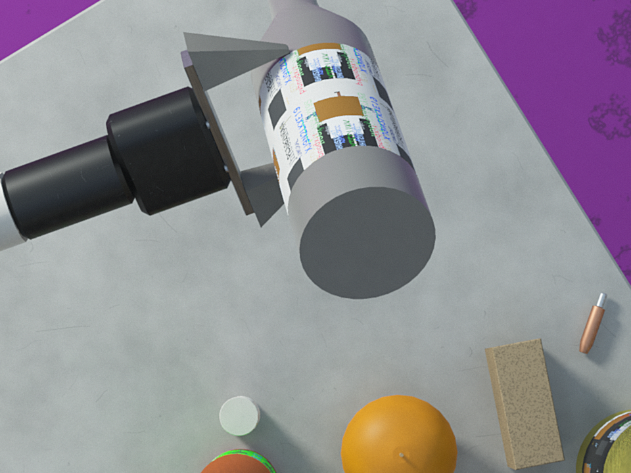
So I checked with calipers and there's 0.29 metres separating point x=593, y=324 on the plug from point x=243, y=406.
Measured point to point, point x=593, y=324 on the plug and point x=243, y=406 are 0.29 metres apart.
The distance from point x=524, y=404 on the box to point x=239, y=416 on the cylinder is 0.22 metres.
